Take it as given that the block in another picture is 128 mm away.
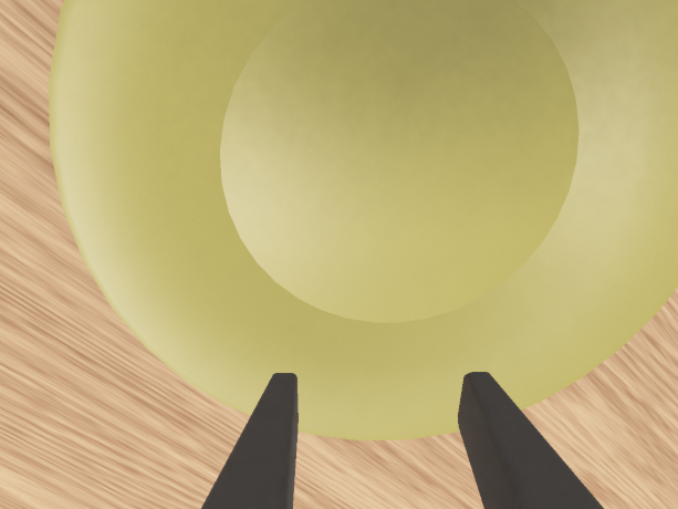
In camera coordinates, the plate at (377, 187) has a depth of 172 mm.
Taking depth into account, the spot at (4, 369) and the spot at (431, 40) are 197 mm apart.
